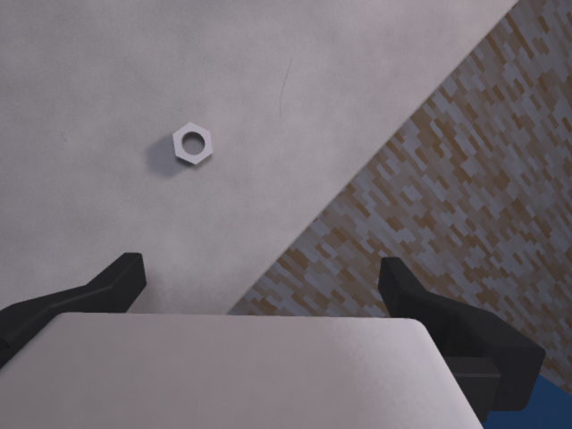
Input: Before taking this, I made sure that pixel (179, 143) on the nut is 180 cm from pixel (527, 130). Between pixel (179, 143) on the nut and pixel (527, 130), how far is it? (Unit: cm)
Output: 180 cm
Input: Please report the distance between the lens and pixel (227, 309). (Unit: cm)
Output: 23.6 cm
